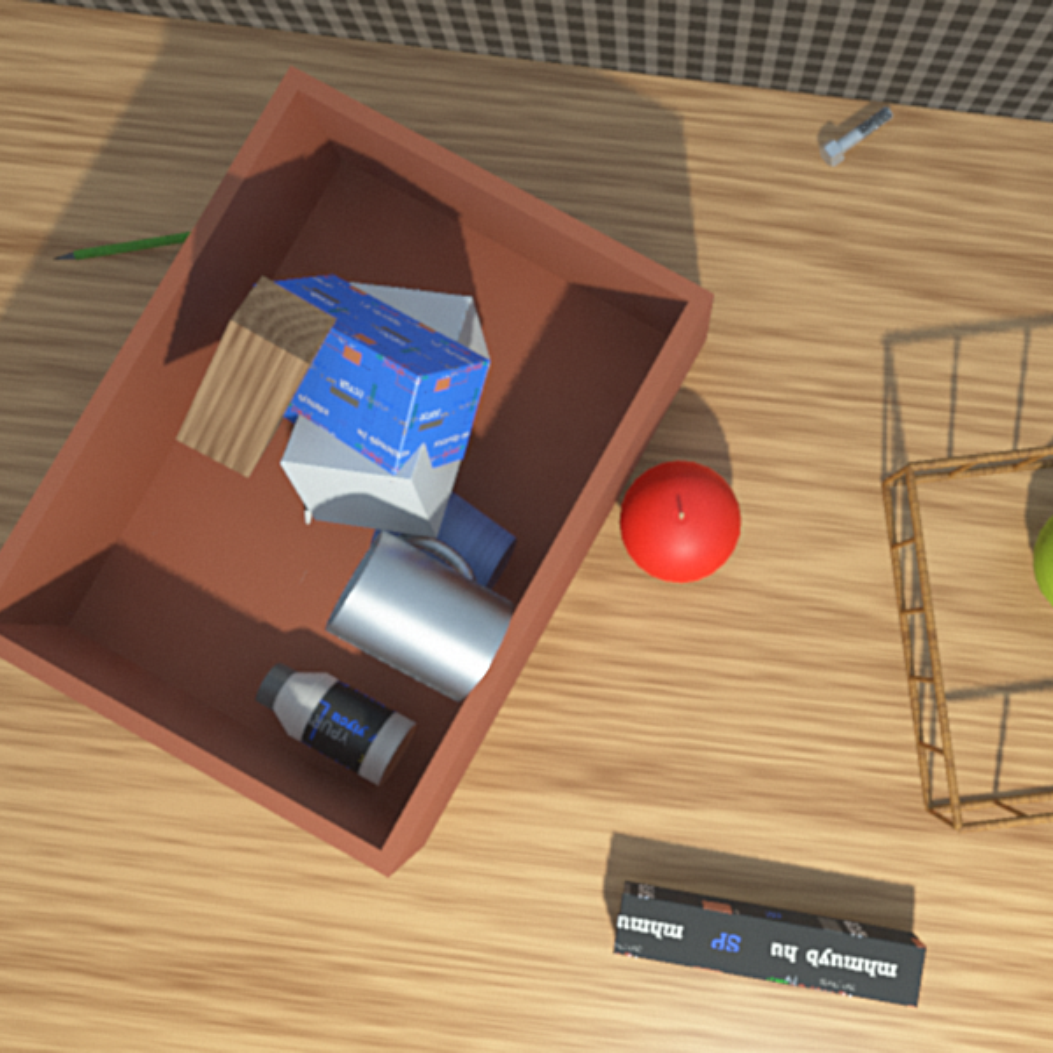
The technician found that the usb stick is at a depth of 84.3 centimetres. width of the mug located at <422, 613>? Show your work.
Depth ≈ 74.3 cm
Edges: (355, 571), (498, 647)
Span in the image = √((498 − 355)² + (647 − 571)²) = 162 px
Focal length ≈ 1290 px
Real span = depth × span in the image / focal length = 74.3 × 162 / 1290 = 9.3 cm
